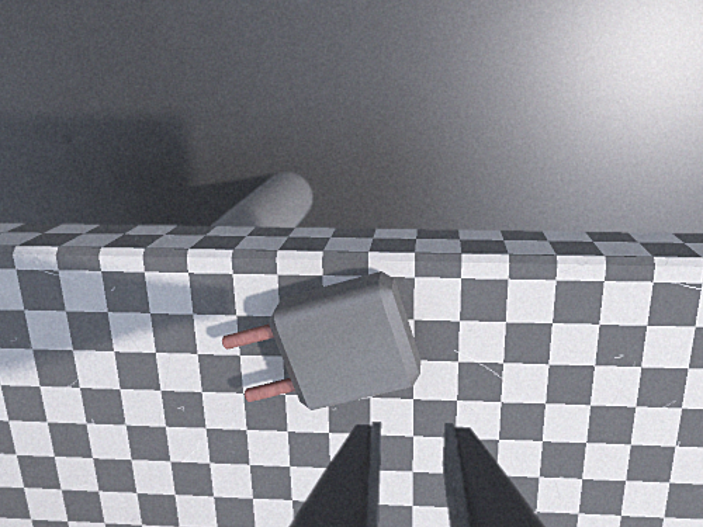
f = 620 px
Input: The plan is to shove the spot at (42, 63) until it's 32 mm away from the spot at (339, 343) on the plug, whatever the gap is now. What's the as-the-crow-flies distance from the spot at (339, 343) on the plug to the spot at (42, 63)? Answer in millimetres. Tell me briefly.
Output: The distance is about 1142 mm.
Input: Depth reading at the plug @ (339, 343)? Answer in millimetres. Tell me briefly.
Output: Close to 179 mm.
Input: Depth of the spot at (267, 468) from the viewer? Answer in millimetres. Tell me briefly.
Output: The camera is 217 mm from the spot at (267, 468).
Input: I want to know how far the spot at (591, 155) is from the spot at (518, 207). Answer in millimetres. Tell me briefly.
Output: They're about 151 mm apart.
